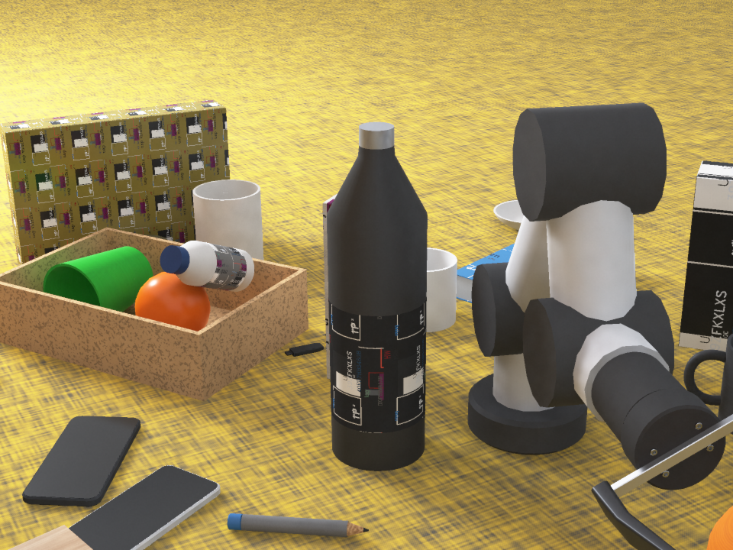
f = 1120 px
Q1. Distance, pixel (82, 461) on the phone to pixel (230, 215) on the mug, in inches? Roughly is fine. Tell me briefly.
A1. Somewhere around 19 inches.

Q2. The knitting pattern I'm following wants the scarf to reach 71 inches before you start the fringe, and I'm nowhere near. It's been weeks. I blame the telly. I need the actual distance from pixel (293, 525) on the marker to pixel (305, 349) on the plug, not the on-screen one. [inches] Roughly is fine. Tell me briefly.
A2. Around 13 inches.

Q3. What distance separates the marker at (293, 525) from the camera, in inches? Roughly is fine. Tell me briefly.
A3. 37 inches or so.

